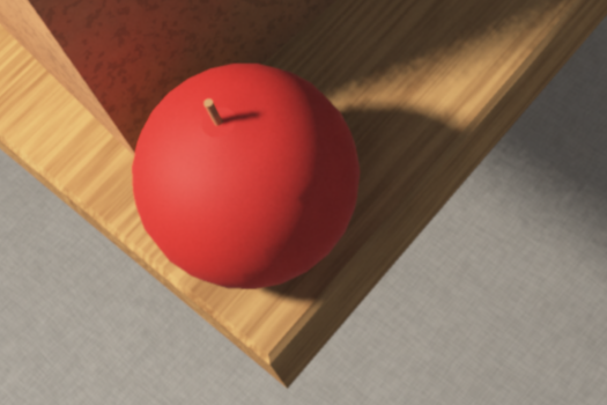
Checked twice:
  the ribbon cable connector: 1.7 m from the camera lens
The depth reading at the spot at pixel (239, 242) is 0.292 m.
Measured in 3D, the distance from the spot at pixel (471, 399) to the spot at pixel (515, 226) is 0.182 m.
